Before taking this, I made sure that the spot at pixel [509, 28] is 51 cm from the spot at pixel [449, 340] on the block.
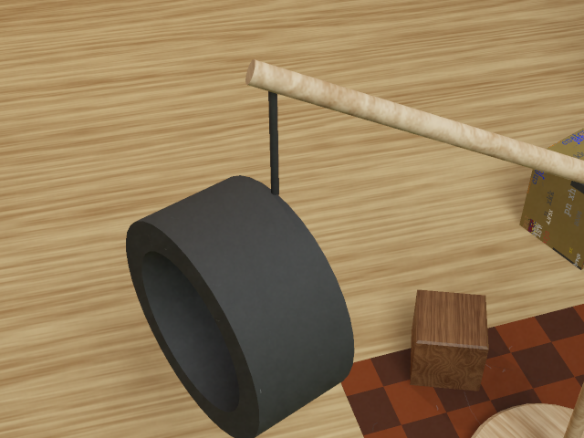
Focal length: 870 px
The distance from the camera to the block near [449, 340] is 58 cm.
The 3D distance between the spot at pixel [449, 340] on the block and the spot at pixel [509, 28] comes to 51 cm.
